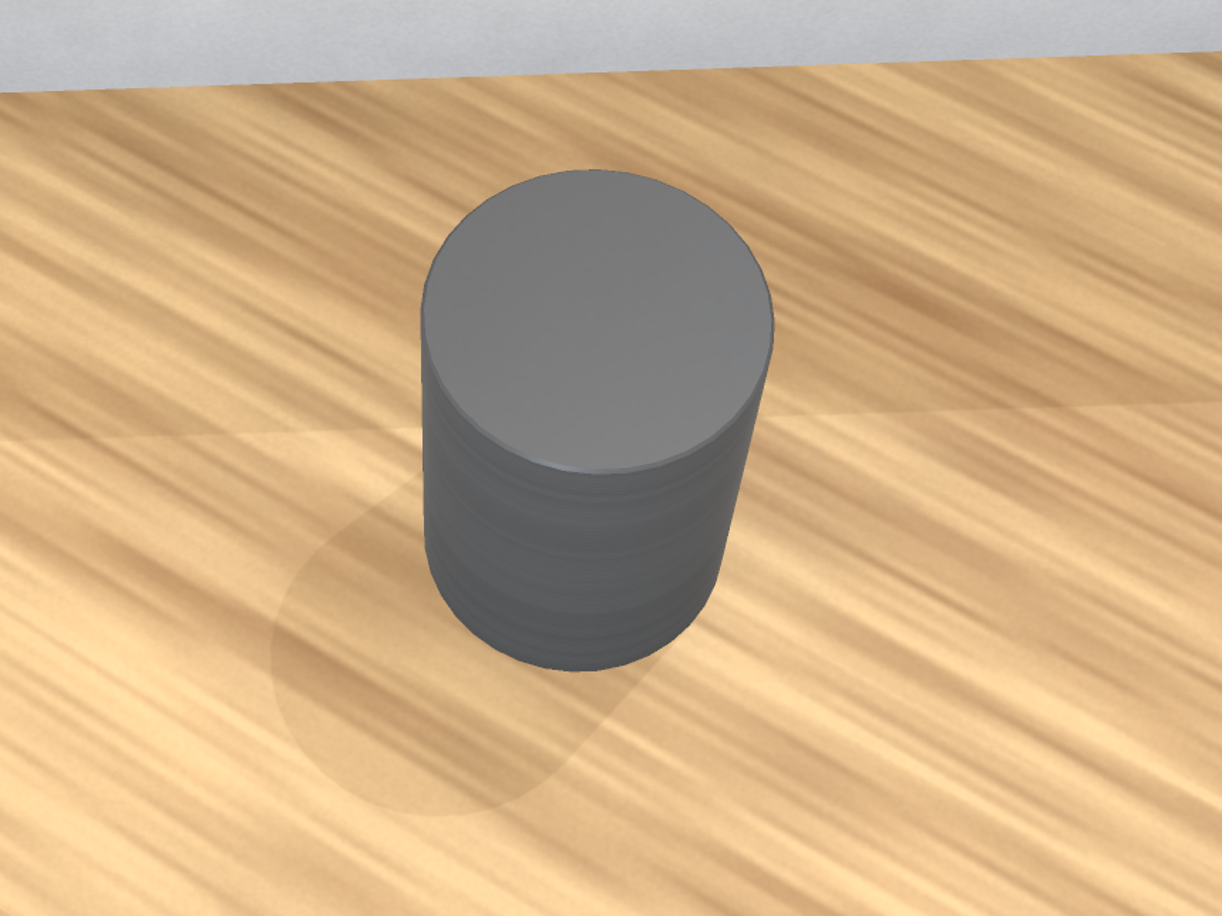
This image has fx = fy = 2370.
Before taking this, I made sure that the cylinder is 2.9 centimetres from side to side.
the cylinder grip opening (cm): 2.9
